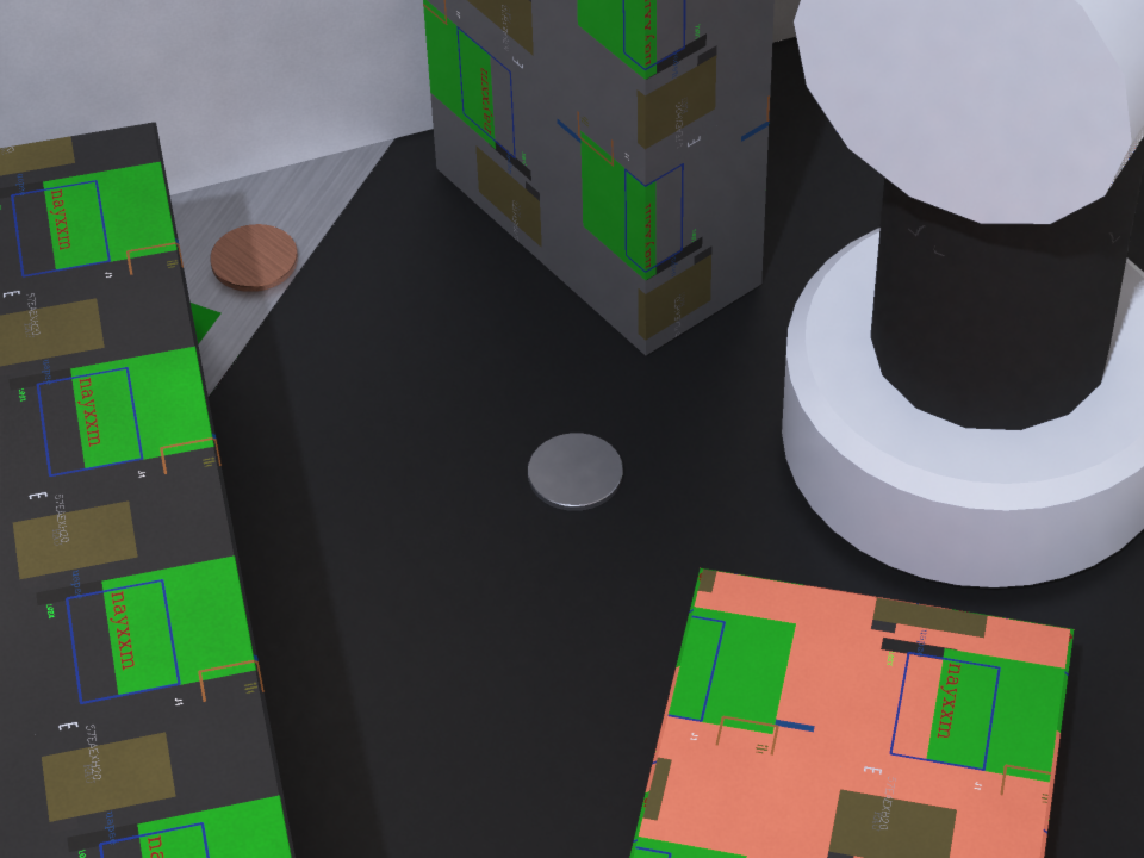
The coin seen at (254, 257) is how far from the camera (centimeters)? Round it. 68 centimetres.
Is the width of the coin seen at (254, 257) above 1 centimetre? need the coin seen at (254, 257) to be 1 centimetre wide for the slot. Yes.
